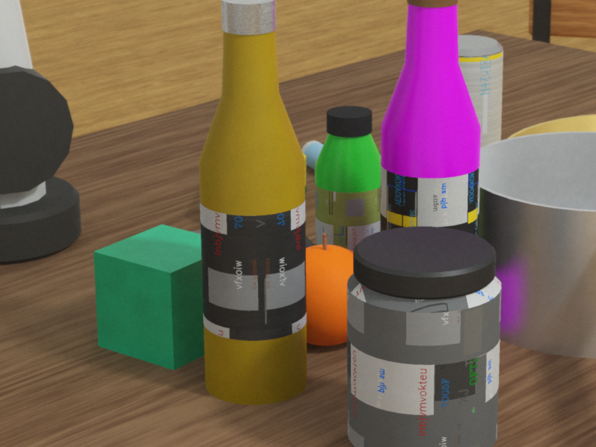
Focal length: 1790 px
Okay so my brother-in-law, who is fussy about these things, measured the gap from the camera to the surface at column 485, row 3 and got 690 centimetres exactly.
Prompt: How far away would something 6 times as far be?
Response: That would be 4140 centimetres.

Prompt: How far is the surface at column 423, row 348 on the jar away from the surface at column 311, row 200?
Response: I get 56.1 centimetres.

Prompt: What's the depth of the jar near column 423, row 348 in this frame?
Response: That's 109.8 centimetres.

